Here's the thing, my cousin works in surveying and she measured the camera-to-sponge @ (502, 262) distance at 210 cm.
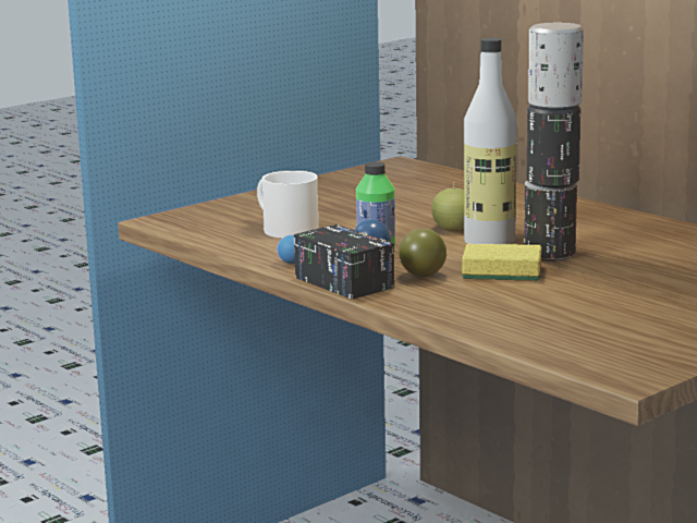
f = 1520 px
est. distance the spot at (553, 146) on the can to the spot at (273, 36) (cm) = 72
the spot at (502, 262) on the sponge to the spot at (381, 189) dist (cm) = 24
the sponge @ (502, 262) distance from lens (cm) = 210
